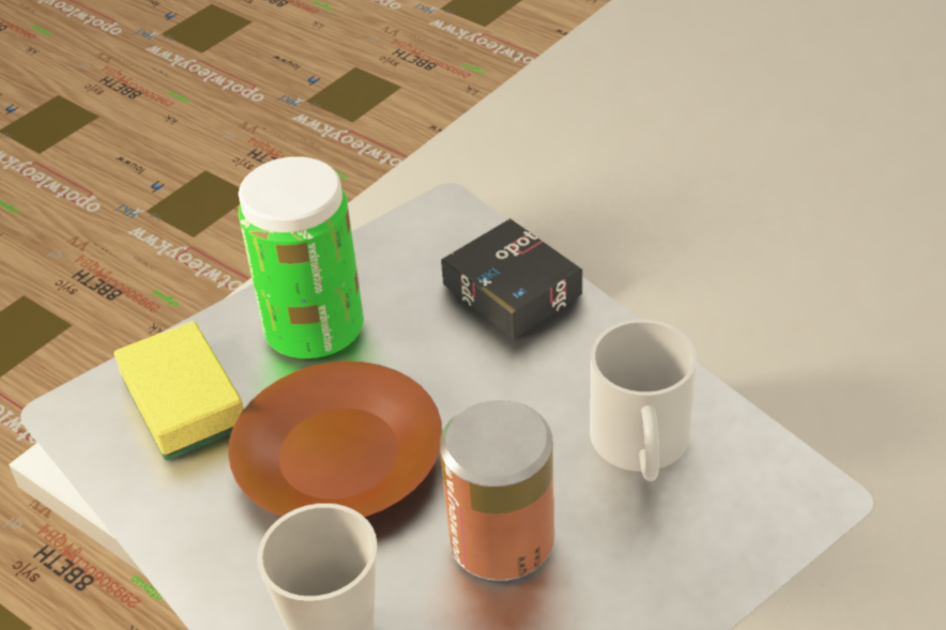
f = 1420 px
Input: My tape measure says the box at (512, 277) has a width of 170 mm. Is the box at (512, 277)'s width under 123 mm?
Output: Nope.
